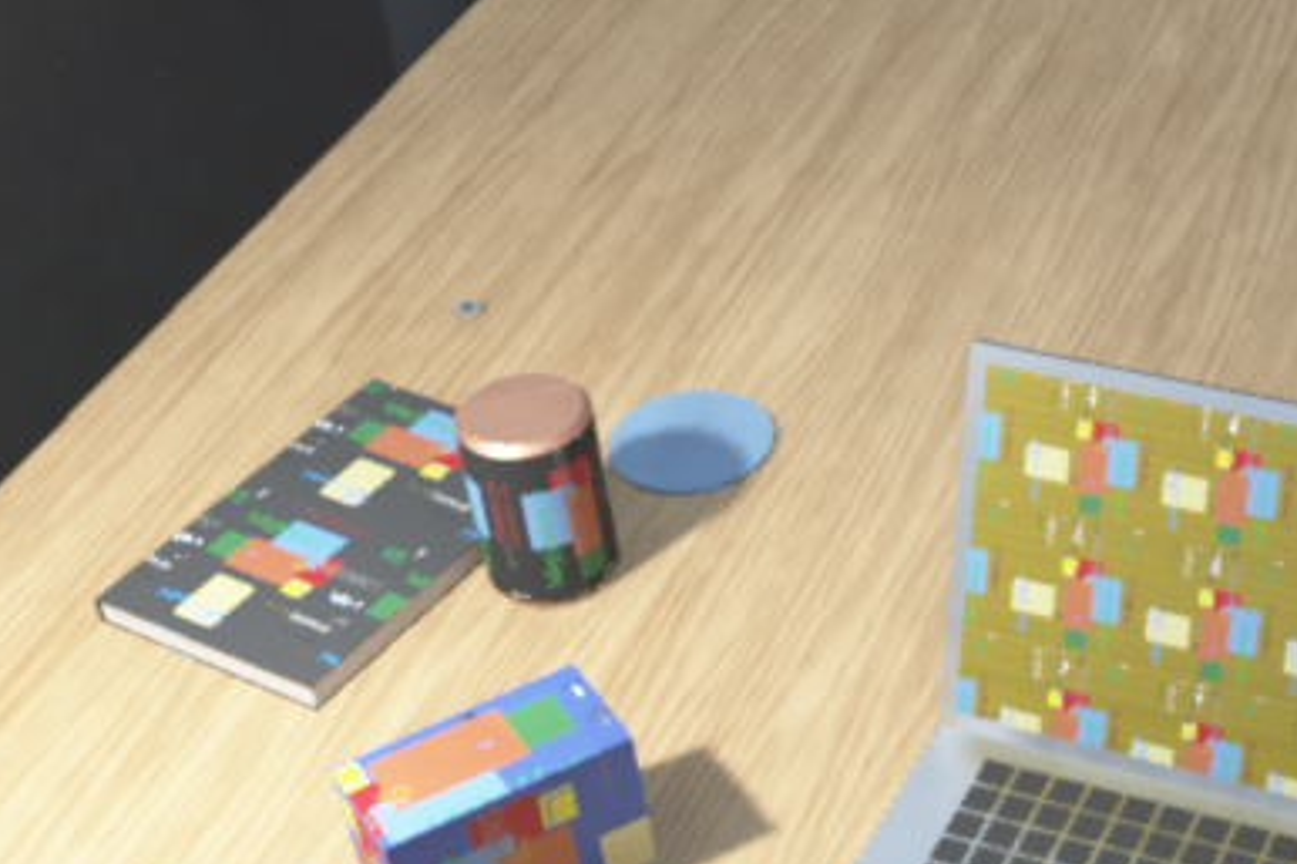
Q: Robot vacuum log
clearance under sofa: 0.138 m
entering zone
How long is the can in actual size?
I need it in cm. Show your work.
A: Depth ≈ 138.6 cm
Edges: (515, 374), (560, 602)
Size in the image = √((560 - 515)² + (602 - 374)²) = 232 px
Focal length ≈ 2550 px
Real size = depth × size in the image / focal length = 138.6 × 232 / 2550 = 12.6 cm
